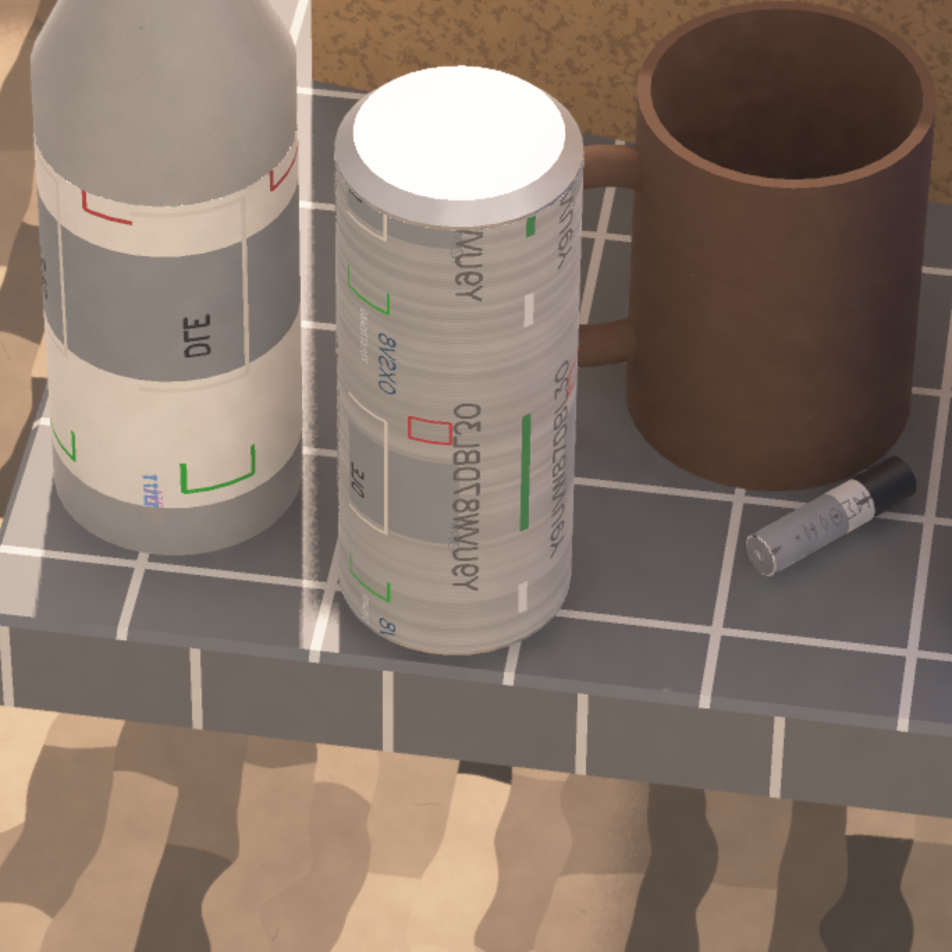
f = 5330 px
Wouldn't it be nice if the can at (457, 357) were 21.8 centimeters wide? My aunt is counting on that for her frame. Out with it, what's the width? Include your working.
Depth ≈ 116.0 cm
Opposite edges: (337, 361), (576, 361)
Apparent size = 576 - 337 = 239 px
Real size = depth × apparent size / focal length = 116.0 × 239 / 5330 = 5.2 cm
